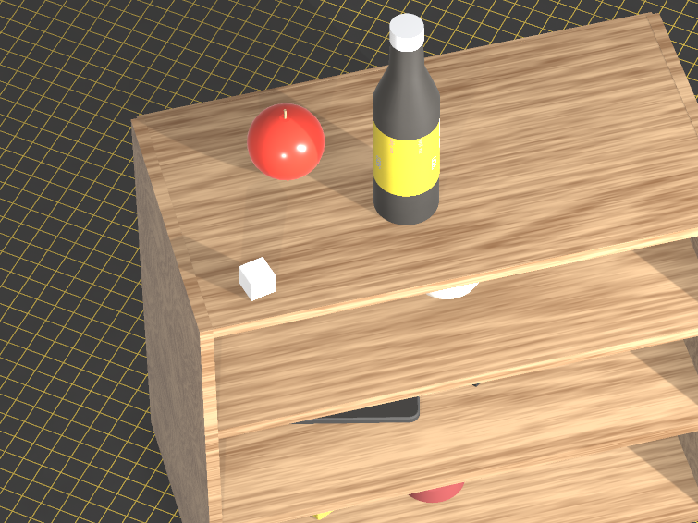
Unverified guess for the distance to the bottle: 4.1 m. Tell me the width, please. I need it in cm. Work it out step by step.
Distance ≈ 407.8 cm
Edges: (373, 119), (439, 119)
Apparent span = 439 - 373 = 66 px
Focal length ≈ 4590 px
Real span = distance * apparent span / focal length = 407.8 * 66 / 4590 = 5.9 cm
